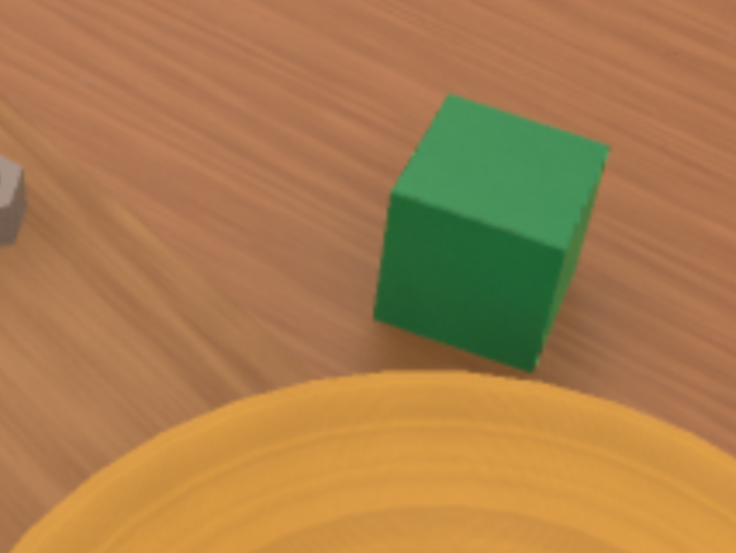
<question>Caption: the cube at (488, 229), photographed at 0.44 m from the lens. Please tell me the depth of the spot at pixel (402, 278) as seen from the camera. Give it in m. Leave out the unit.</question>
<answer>0.467</answer>
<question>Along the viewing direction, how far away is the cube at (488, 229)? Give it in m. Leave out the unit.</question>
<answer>0.44</answer>
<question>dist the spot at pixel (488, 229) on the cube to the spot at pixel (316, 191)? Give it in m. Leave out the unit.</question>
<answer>0.11</answer>
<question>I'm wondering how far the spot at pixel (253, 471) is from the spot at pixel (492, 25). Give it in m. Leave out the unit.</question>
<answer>0.294</answer>
